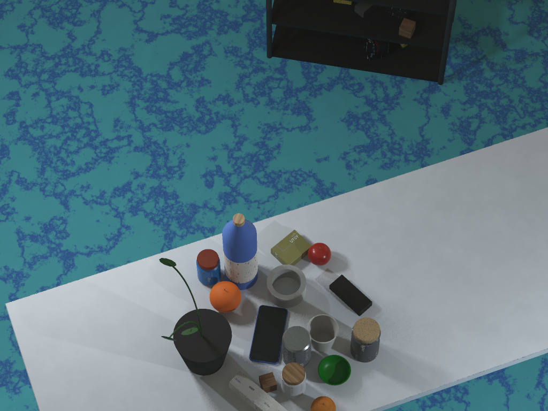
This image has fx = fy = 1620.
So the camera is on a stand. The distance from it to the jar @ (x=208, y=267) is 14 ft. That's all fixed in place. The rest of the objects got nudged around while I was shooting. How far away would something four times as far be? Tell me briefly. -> It works out to 56 ft.
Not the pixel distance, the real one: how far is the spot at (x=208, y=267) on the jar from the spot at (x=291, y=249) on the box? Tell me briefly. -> It comes to 0.8 ft.
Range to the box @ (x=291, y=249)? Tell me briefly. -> The camera is 14.4 ft from the box @ (x=291, y=249).
